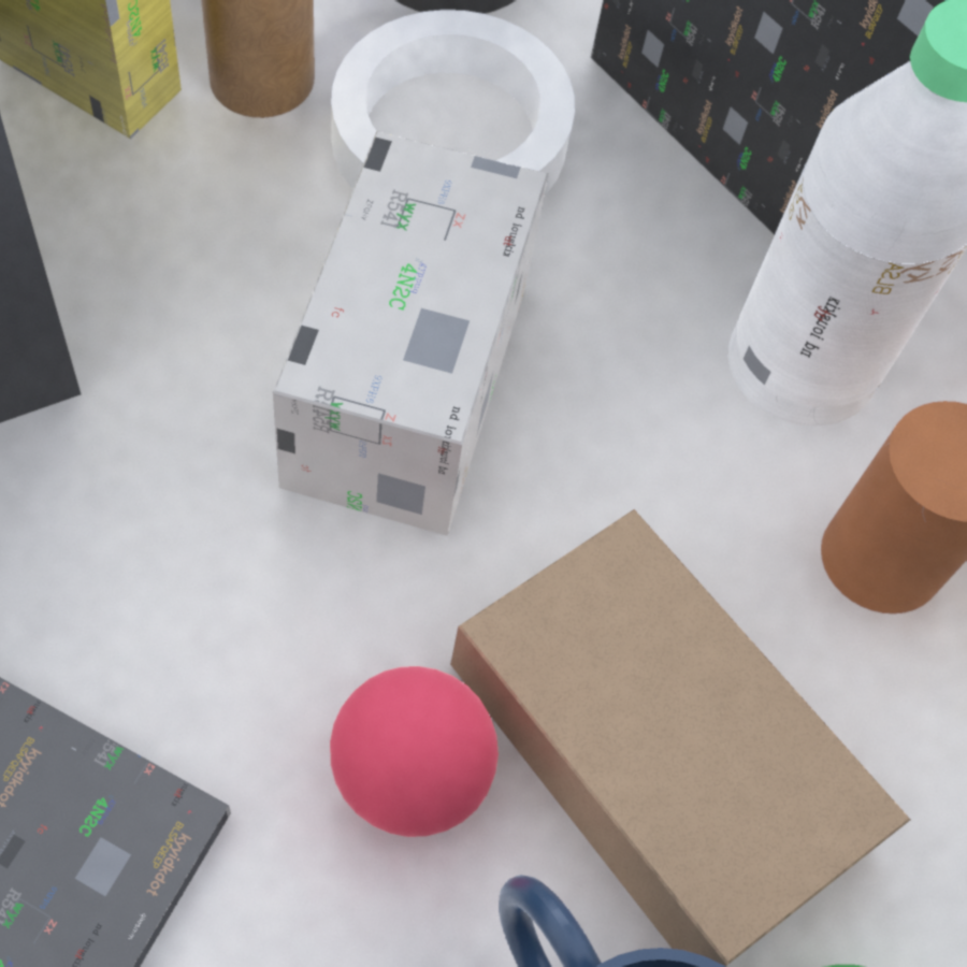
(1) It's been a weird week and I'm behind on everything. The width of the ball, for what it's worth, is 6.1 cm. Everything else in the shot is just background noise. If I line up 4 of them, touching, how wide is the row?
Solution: 24.4 cm
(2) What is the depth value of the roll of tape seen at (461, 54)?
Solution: approx. 73.5 cm
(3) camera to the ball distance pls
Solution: approx. 51.8 cm
